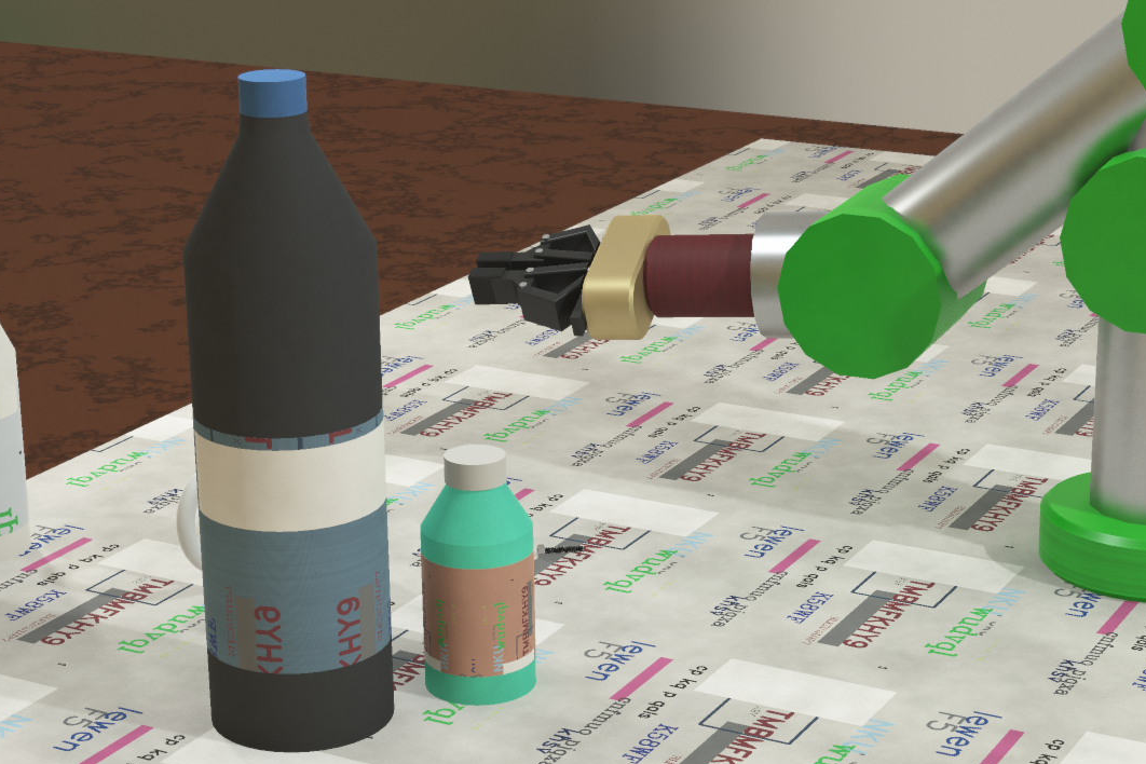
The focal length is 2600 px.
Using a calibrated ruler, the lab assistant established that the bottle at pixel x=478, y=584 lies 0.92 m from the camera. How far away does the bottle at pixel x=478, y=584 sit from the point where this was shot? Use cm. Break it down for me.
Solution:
Depth = 92.0 cm (as stated)
There's nothing to calculate: the depth is 92.0 cm.
